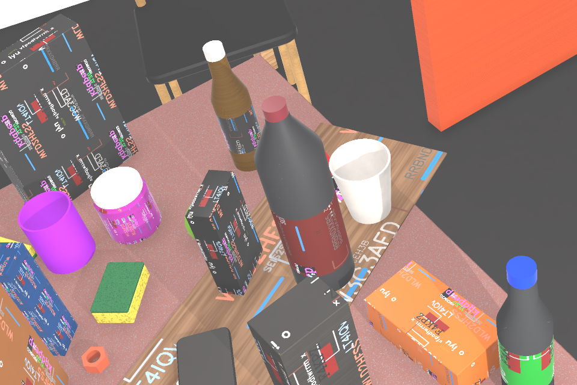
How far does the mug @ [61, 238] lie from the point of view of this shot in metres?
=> 1.3 m.
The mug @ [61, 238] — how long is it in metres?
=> I'd put the mug @ [61, 238] at 0.13 m.
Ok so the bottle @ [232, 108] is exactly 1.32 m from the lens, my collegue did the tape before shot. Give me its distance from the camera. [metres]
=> 1.32 m, going by the figure you gave.
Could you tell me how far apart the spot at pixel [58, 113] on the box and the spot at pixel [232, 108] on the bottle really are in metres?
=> It comes to 0.28 m.
